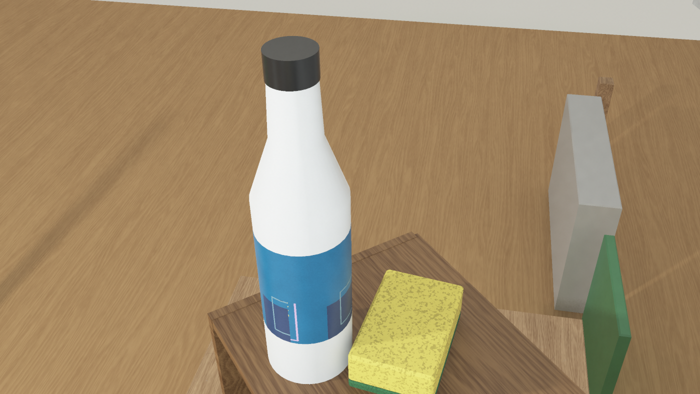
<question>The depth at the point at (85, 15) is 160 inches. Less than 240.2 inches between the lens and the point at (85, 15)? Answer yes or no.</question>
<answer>Yes</answer>
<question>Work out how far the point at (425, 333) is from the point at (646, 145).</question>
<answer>108.6 inches</answer>
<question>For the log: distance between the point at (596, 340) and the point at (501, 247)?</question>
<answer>24 inches</answer>
